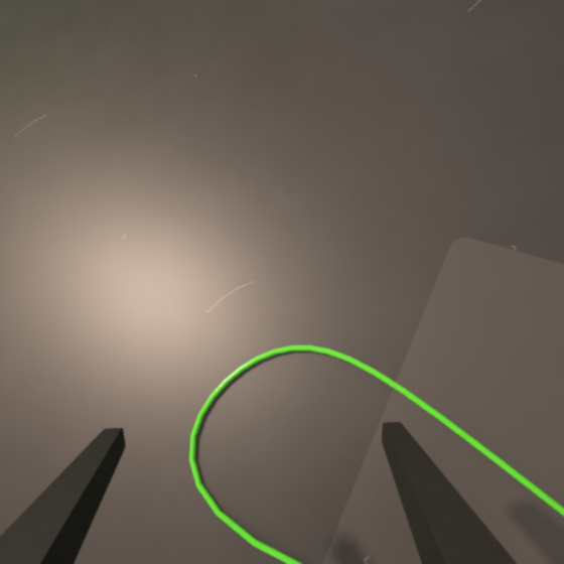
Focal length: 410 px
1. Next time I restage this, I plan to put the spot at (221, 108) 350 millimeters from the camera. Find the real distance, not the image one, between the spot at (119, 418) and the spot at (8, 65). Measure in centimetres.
It's about 42.5 cm.
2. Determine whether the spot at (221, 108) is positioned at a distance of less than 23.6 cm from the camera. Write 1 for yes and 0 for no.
0
